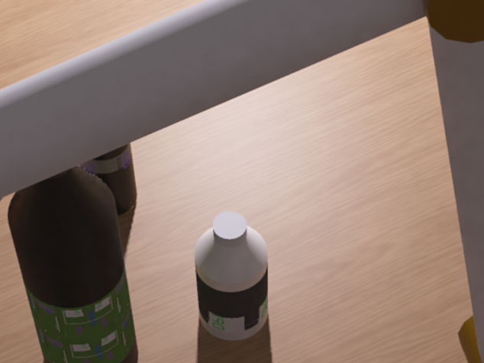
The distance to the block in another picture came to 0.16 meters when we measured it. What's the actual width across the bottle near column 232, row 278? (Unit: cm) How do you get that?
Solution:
Depth ~ 131.0 cm
Endpoints: (196, 278), (267, 273)
Apparent size = sqrt((267 - 196)**2 + (278 - 273)**2) = 71 px
Focal length ~ 1450 px
Actual size = depth * apparent size / focal length = 131.0 * 71 / 1450 = 6.4 cm
